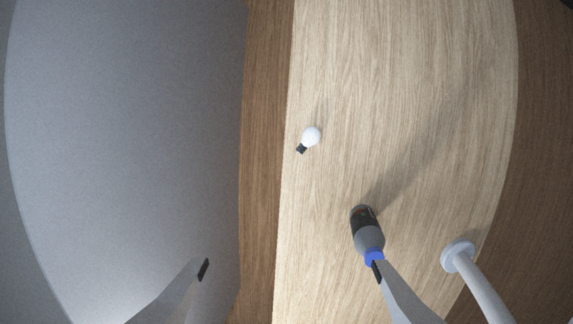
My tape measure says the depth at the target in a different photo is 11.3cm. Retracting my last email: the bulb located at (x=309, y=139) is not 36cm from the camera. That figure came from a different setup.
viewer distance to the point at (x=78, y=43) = 26.5cm.
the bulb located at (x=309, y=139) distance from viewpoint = 39.6cm.
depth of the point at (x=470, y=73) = 34.7cm.
